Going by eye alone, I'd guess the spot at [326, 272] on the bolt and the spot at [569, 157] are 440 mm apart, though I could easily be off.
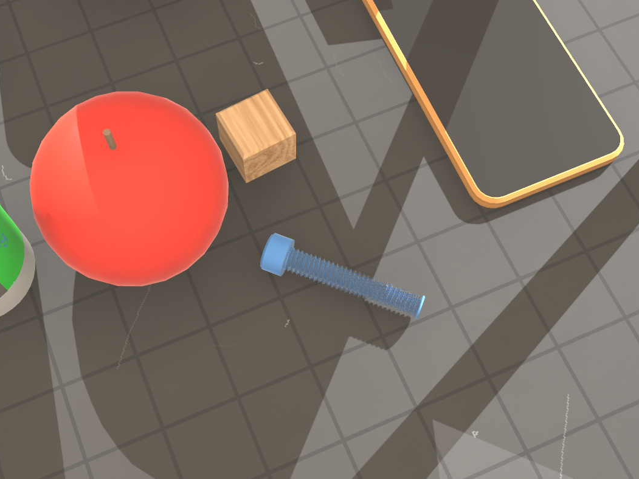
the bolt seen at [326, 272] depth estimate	327 mm
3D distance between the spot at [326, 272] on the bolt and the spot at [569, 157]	115 mm
